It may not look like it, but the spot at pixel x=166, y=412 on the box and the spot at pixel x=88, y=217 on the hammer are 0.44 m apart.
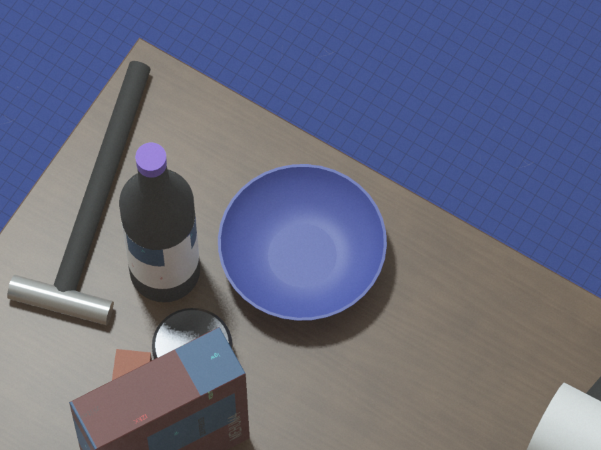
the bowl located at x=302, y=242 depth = 4.04 m
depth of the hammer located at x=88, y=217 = 4.03 m
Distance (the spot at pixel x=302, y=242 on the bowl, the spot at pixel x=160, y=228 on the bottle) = 0.31 m
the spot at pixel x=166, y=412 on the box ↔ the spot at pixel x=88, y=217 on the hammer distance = 0.44 m
